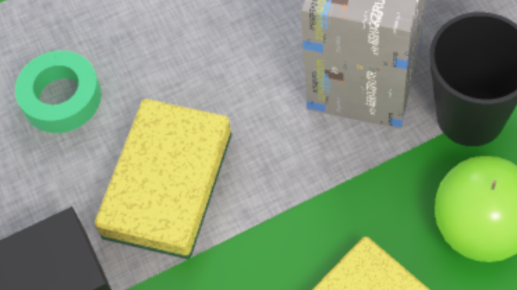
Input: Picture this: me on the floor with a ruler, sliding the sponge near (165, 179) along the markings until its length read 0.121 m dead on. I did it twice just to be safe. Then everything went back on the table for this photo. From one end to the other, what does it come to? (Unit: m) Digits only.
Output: 0.121
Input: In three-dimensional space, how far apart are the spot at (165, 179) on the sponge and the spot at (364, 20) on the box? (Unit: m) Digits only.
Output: 0.216
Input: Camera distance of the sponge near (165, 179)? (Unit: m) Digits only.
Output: 0.874
